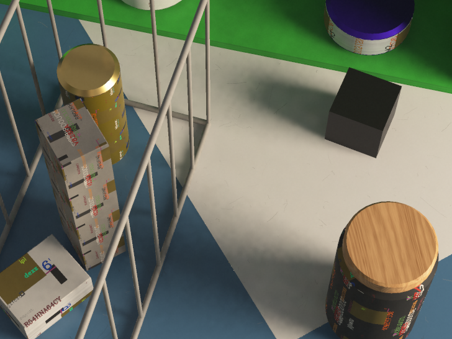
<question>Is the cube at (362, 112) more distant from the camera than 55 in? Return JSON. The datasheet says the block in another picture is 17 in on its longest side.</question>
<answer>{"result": false}</answer>
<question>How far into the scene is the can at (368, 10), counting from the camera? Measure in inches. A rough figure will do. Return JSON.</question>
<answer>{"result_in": 45}</answer>
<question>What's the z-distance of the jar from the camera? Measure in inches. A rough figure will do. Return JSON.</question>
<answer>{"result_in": 36}</answer>
